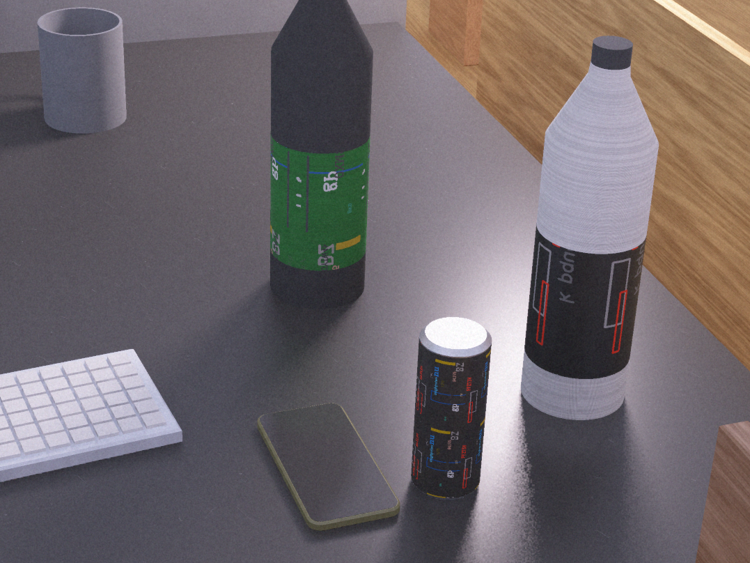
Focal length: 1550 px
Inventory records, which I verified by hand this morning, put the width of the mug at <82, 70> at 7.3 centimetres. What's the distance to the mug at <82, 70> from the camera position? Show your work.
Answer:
Physical size: about 7.3 cm (your figure)
Edge pixels: (41, 72), (124, 68)
Size in the image = sqrt((124 - 41)^2 + (72 - 68)^2) = 83 px
Depth = focal length * physical size / size in the image = 1550 * 7.3 / 83 = 136.3 cm
